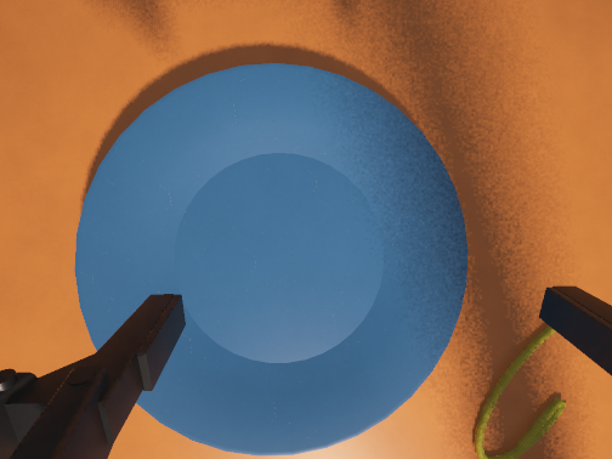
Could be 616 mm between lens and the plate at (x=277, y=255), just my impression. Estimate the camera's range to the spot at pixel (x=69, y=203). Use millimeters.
229 mm or so.

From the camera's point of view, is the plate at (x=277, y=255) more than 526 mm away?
No.

